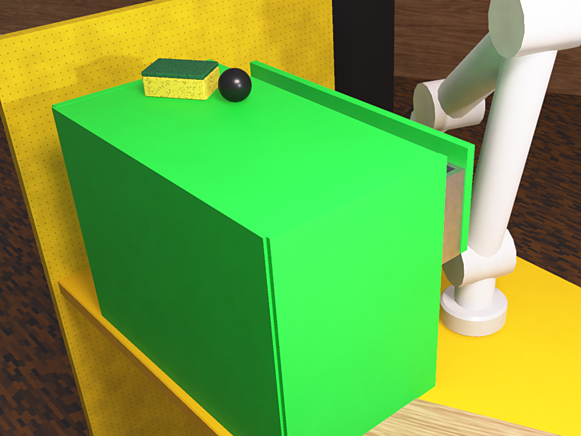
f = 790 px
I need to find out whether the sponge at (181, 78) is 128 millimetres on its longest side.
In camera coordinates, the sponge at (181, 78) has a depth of 1000 millimetres.
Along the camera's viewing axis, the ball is 973 millimetres out.
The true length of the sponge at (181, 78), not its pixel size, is 96 millimetres.
